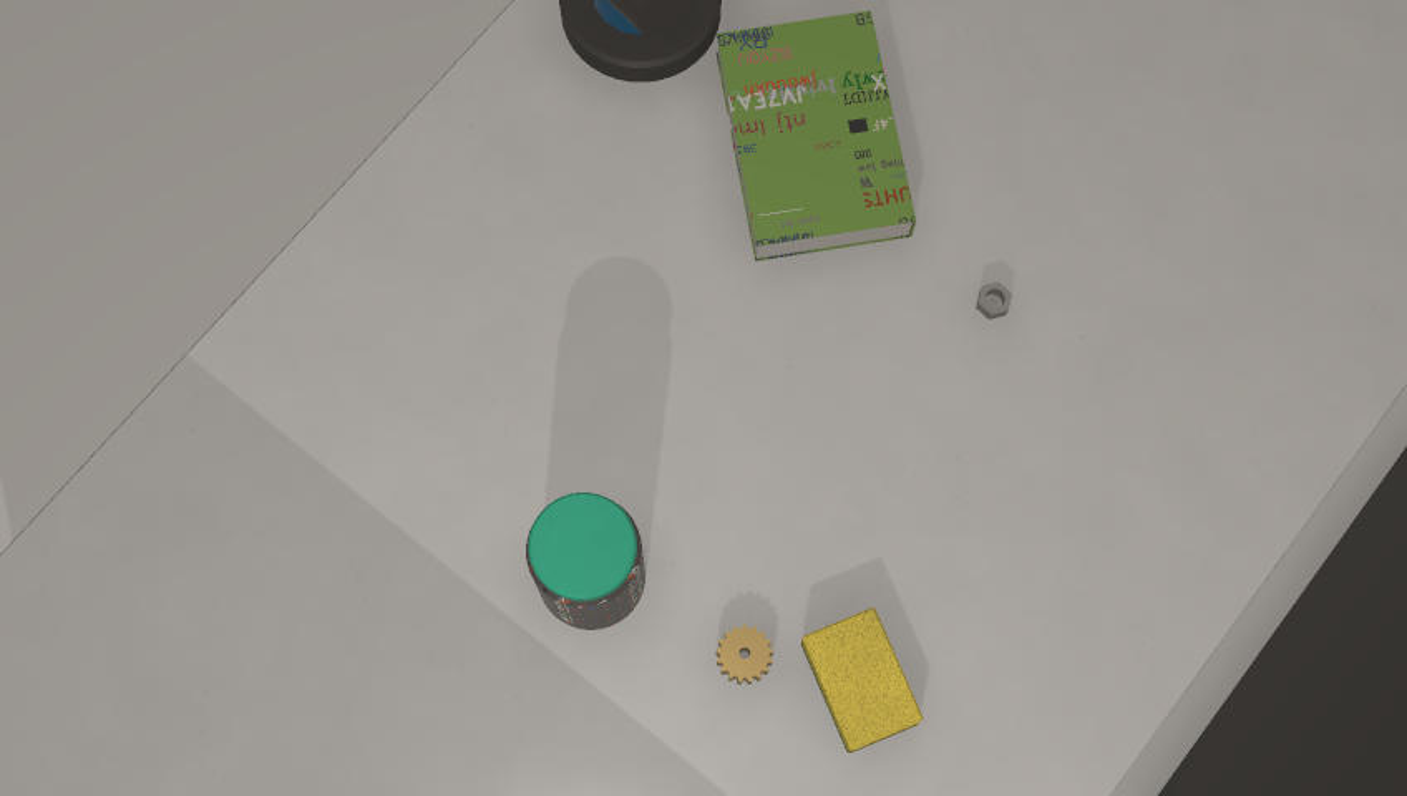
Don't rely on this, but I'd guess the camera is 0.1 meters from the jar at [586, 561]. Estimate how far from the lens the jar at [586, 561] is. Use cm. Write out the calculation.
Real span ≈ 8.2 cm
Edges: (536, 585), (639, 536)
Span in pixels = √((639 − 536)² + (585 − 536)²) = 114 px
Focal length ≈ 1810 px
Depth = focal length × real span / span in pixels = 1810 × 8.2 / 114 = 130.2 cm
